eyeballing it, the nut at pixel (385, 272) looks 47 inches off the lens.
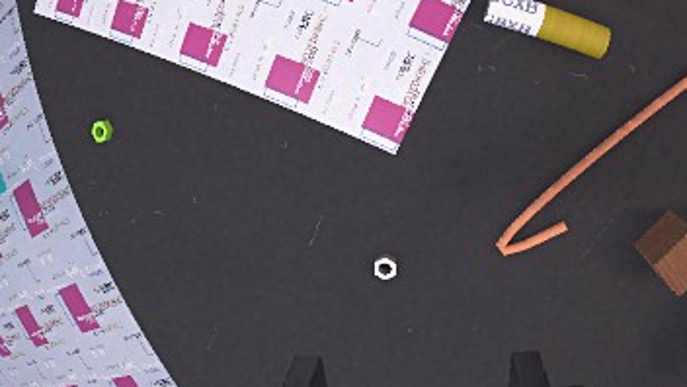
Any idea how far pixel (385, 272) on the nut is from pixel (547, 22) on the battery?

6.7 inches.

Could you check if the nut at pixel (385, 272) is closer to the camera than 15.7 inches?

Yes.

